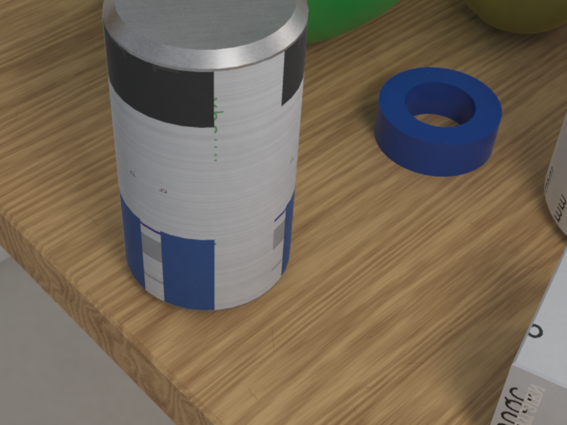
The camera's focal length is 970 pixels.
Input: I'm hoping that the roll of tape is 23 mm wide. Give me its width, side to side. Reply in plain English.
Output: About 53 mm across.
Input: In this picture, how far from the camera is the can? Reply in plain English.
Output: It's roughly 302 mm from the lens.
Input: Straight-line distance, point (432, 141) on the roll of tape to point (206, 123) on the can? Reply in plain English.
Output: Close to 148 mm.
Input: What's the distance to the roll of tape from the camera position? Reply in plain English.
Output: Roughly 417 mm.
